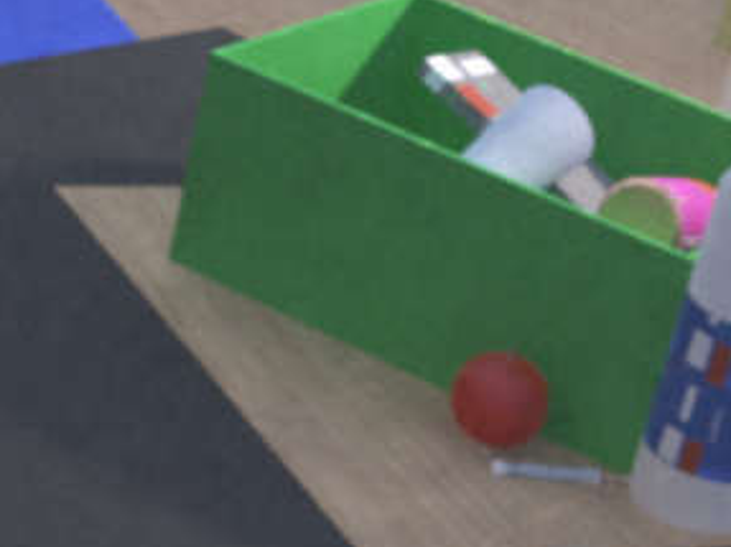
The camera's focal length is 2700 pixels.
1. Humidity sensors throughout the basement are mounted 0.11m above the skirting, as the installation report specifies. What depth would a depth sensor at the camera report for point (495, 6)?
~5.35m.
